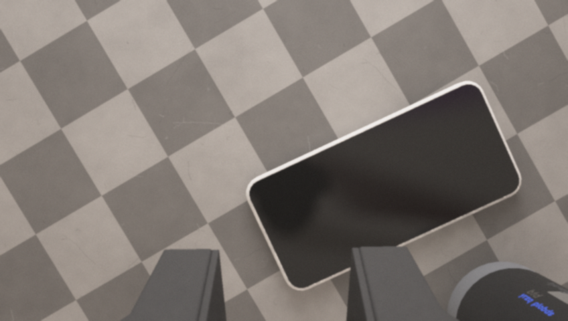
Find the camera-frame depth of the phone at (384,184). 11.2 in
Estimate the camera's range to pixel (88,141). 11.5 in
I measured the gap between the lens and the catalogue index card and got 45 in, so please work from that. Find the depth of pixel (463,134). 11.1 in
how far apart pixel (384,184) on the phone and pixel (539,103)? 4.4 in
